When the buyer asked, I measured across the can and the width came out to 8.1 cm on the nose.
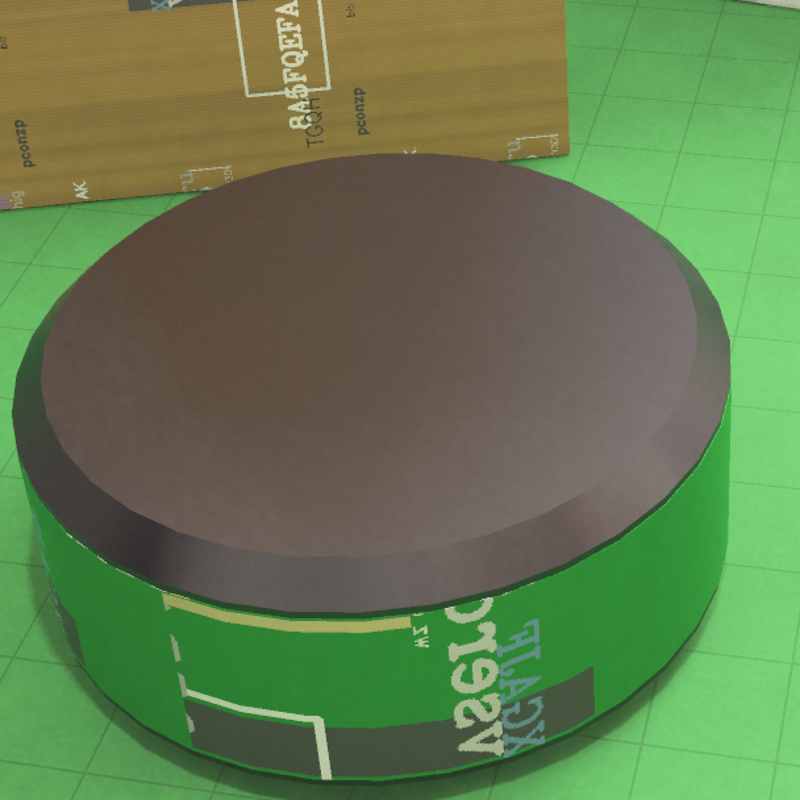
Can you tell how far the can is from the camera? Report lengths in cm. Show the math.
True size ≈ 8.1 cm (your figure)
Edge pixels: (21, 469), (729, 469)
Apparent size = 729 - 21 = 708 px
Focal length ≈ 2120 px
Depth = focal length × true size / apparent size = 2120 × 8.1 / 708 = 24.3 cm
